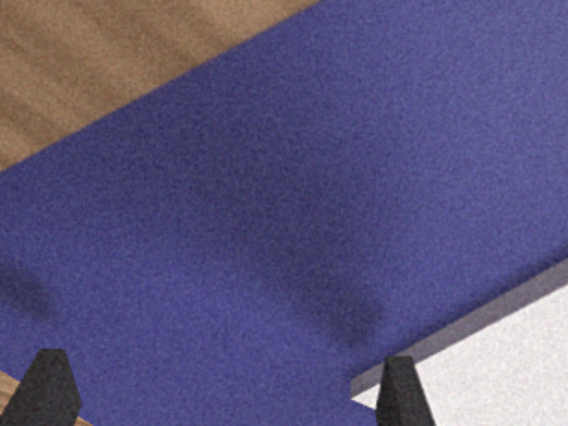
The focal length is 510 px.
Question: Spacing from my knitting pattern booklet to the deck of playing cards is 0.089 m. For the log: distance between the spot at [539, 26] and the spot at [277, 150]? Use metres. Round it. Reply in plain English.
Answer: A straight line from the spot at [539, 26] to the spot at [277, 150] would be 0.04 m long.

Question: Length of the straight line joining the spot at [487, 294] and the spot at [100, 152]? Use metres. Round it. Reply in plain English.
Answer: Measured in 3D, the distance from the spot at [487, 294] to the spot at [100, 152] is 0.08 m.

